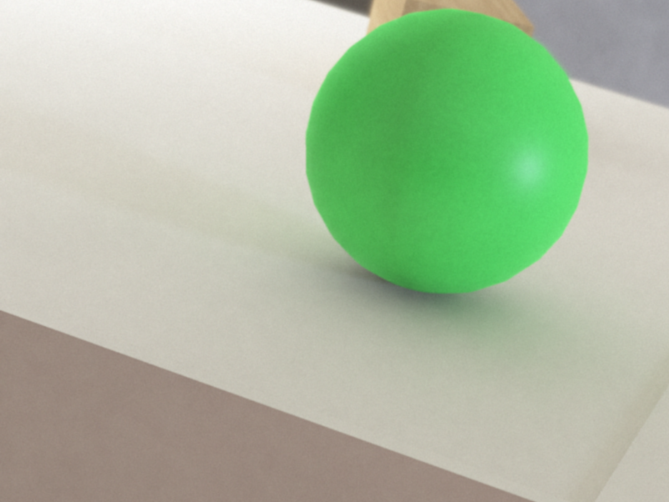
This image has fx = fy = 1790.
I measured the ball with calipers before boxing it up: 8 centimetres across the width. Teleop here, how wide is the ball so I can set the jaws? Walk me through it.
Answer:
True size ≈ 8.0 cm (your figure)
There's nothing to calculate: the width is 8.0 cm.
